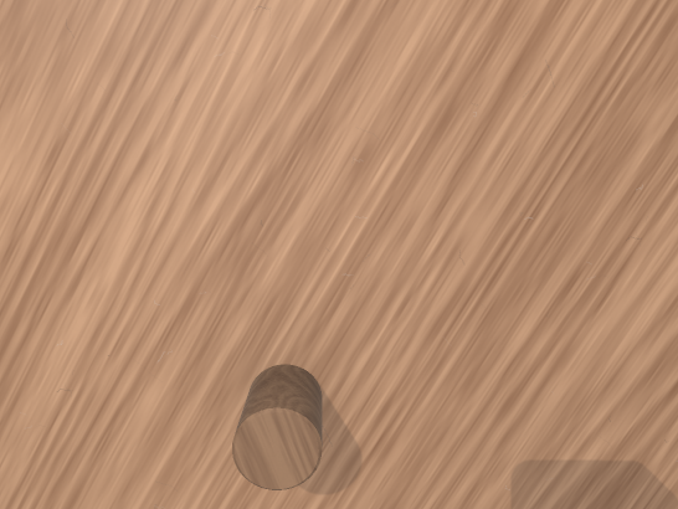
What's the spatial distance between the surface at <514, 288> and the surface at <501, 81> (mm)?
approximately 78 millimetres
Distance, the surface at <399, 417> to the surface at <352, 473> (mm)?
approximately 31 millimetres
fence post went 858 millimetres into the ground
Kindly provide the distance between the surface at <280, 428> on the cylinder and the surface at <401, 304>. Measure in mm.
approximately 69 millimetres
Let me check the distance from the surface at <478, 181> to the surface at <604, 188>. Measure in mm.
approximately 49 millimetres
